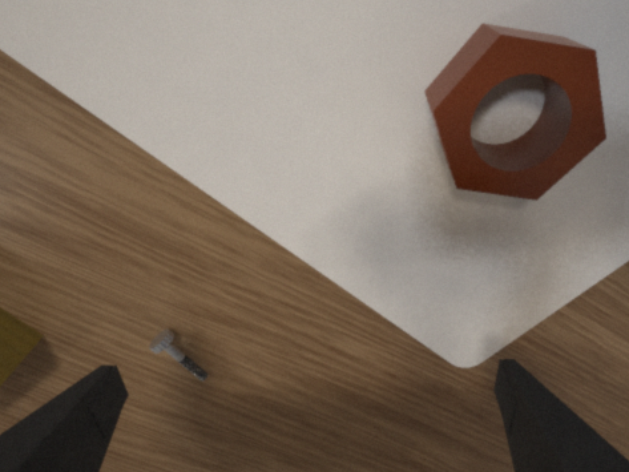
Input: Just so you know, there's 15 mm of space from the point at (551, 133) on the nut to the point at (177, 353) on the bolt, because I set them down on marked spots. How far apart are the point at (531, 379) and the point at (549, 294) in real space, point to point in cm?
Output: ~5.6cm
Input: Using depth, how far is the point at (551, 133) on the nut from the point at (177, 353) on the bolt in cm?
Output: 15 mm can't be right. It looks like about 15.1cm.
